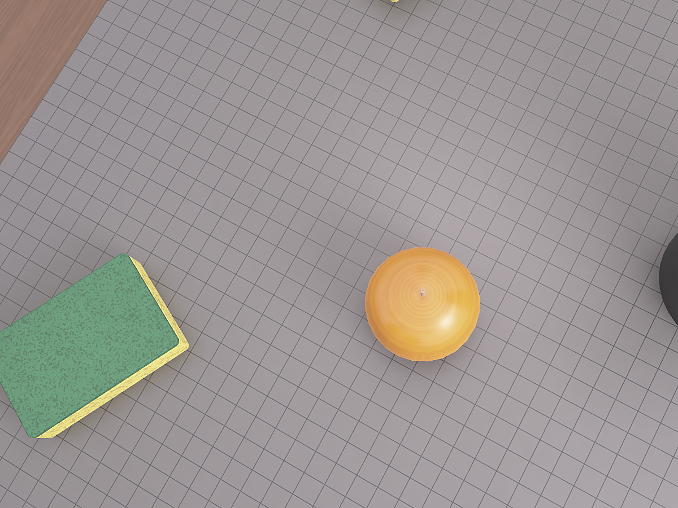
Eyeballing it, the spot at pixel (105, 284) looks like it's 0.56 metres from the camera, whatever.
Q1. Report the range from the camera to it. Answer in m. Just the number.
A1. 0.498

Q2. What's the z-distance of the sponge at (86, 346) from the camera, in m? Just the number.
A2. 0.49

